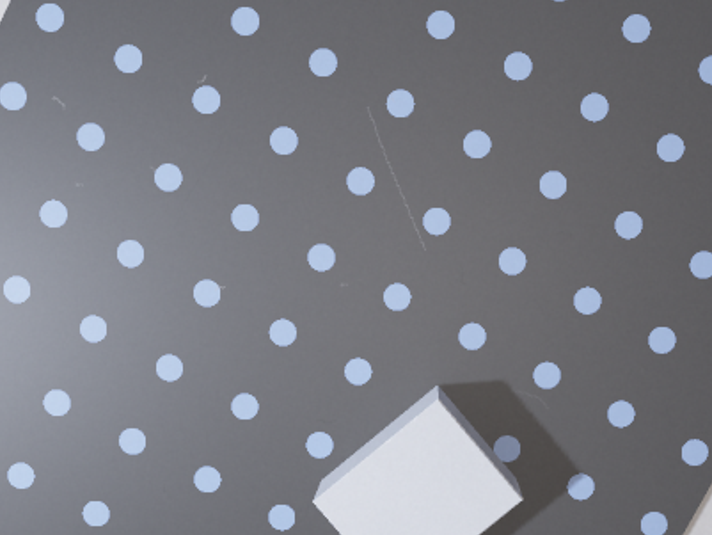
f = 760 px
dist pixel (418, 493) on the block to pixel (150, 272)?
3.8 in

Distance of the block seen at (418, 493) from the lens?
7.9 in

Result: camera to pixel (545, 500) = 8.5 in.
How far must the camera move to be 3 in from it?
5.5 in

